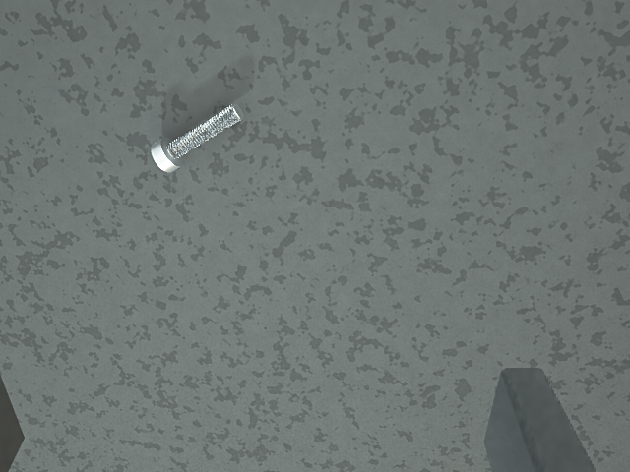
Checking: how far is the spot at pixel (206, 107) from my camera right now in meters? Approx. 0.208 m.
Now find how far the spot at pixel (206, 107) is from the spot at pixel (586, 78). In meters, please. Approx. 0.12 m.
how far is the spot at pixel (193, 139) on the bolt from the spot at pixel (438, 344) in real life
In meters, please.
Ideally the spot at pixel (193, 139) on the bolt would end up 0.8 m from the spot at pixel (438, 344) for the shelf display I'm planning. Approx. 0.117 m.
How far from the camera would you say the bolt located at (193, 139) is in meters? Approx. 0.205 m.
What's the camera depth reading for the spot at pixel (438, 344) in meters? Approx. 0.232 m.
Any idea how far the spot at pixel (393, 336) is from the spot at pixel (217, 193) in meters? Approx. 0.085 m.
